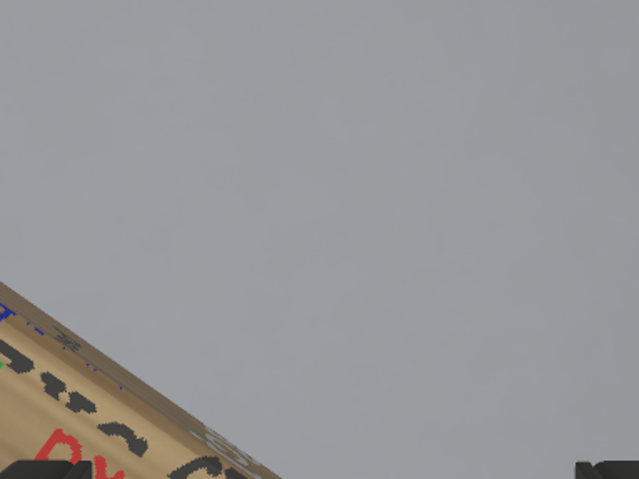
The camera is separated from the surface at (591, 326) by 0.954 m.
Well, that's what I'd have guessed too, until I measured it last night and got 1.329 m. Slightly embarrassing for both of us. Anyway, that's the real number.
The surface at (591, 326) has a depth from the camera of 1.329 m.
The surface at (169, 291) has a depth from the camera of 1.25 m.
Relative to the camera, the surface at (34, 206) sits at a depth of 1.229 m.
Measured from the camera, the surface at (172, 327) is 1.25 m away.
